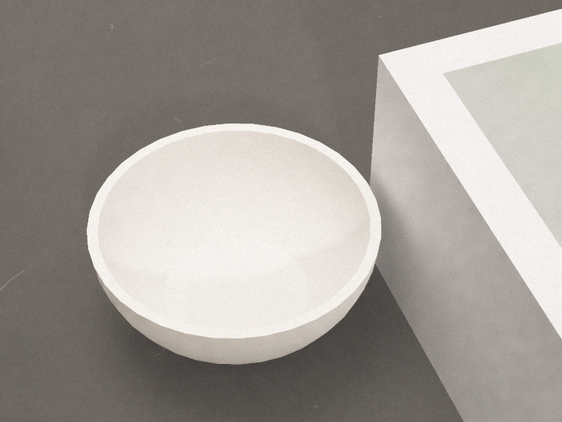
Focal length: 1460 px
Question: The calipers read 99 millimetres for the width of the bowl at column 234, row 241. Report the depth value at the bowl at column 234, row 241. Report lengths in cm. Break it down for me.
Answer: Physical size ≈ 9.9 cm (from the question)
Opposite edges: (88, 244), (379, 244)
Size in the image = 379 − 88 = 291 px
Depth = focal length × physical size ÷ size in the image = 1460 × 9.9 ÷ 291 = 49.7 cm
